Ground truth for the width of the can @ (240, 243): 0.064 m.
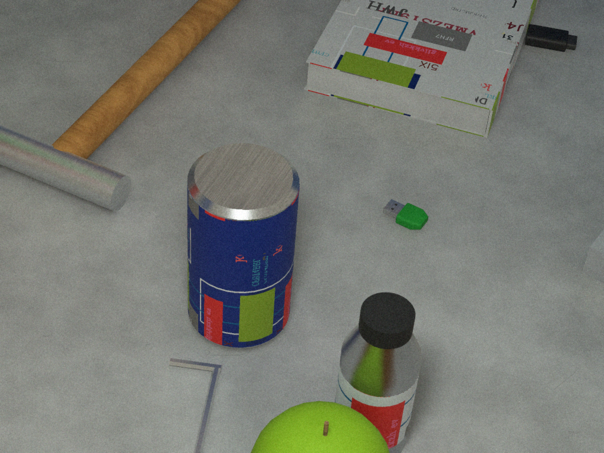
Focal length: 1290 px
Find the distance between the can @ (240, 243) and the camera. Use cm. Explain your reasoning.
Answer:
Physical size = 6.4 cm (as stated)
Edges: (187, 245), (294, 245)
Size in pixels = 294 - 187 = 107 px
Distance = focal length * physical size / size in pixels = 1290 * 6.4 / 107 = 77.2 cm
